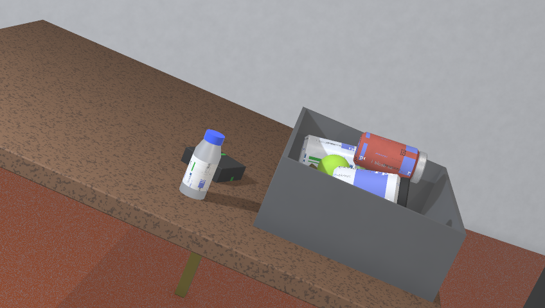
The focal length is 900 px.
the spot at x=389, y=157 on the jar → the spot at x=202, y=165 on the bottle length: 0.38 m
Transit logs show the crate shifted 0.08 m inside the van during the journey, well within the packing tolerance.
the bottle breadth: 0.04 m
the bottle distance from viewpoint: 1.37 m
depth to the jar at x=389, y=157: 1.59 m
